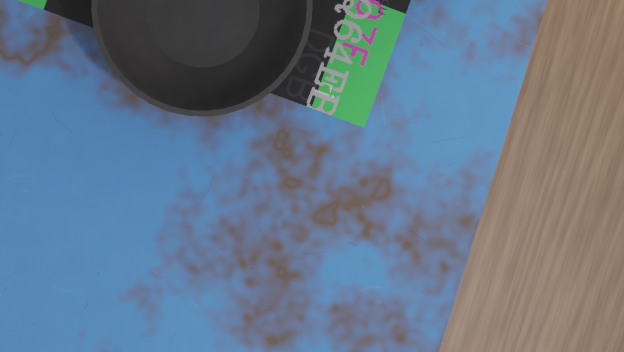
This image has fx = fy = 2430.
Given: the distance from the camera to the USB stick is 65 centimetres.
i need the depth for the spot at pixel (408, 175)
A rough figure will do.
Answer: ~129 centimetres
